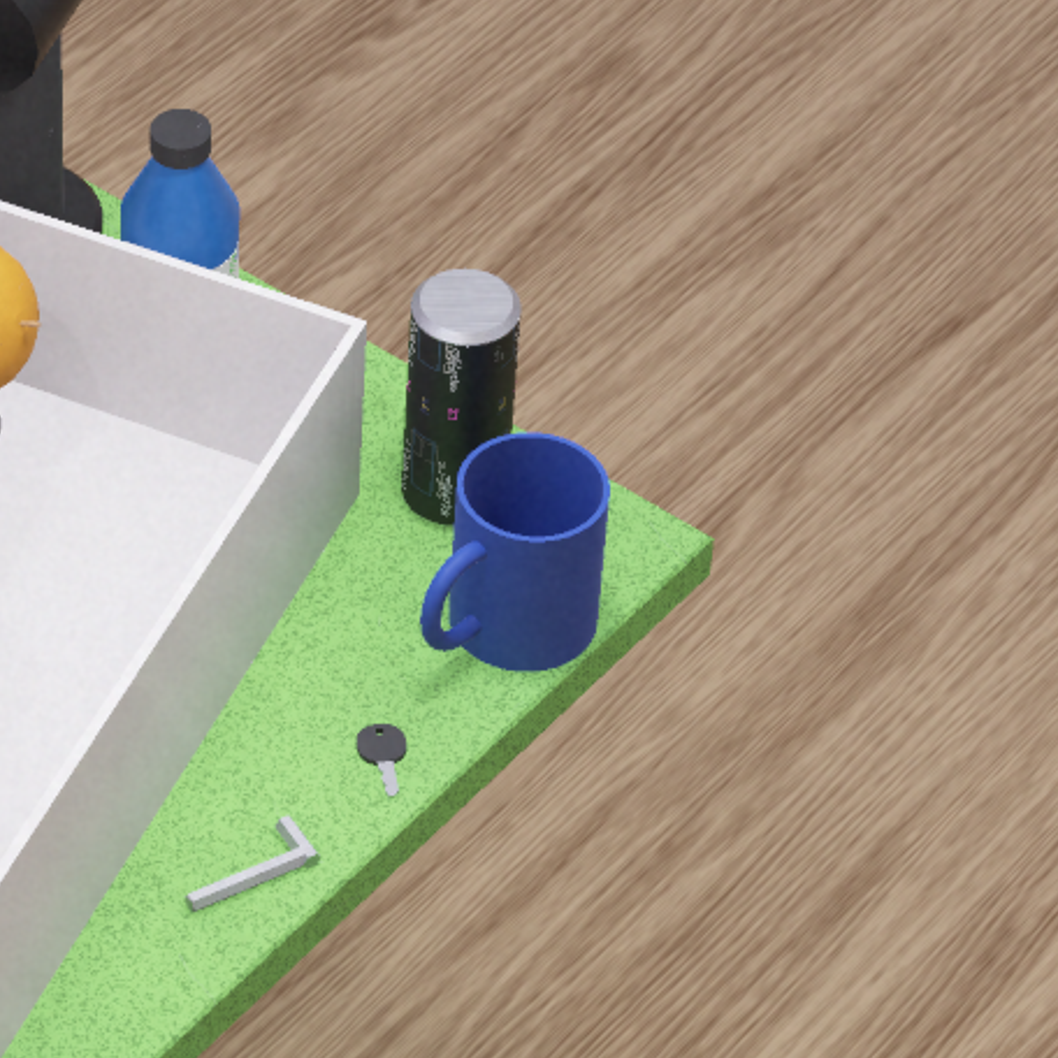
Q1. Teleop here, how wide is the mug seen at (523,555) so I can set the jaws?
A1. approximately 0.07 metres

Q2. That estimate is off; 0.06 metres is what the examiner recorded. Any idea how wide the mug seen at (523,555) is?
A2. 0.06 metres

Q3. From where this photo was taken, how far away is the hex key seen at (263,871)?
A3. approximately 1.97 metres

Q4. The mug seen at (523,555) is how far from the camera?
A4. approximately 2 metres

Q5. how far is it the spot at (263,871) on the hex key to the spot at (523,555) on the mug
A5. approximately 0.16 metres

